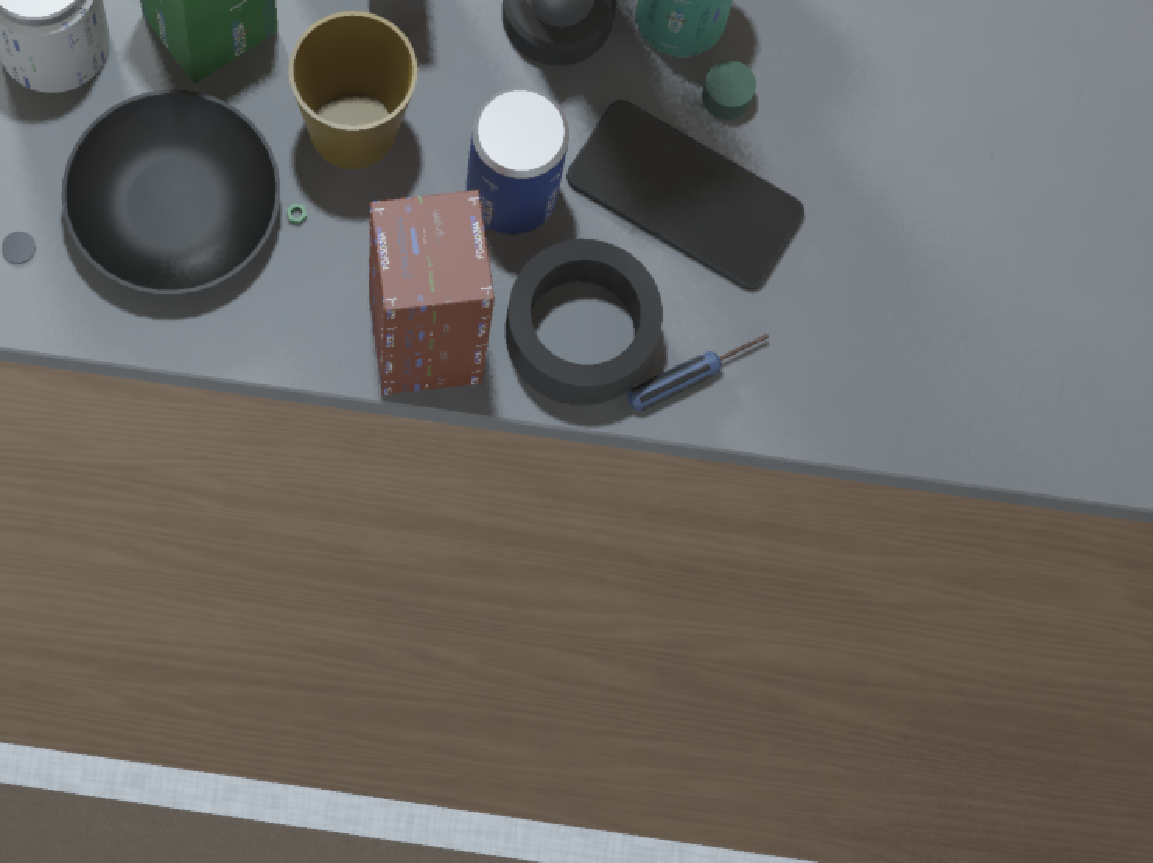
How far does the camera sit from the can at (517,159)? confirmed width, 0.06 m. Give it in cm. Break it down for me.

Physical size ≈ 6.0 cm, as given
Opposite edges: (470, 151), (562, 170)
Apparent size = √((562 − 470)² + (170 − 151)²) = 94 px
Focal length ≈ 2800 px
Distance from the camera = focal length × physical size ÷ apparent size = 2800 × 6.0 ÷ 94 = 178.7 cm
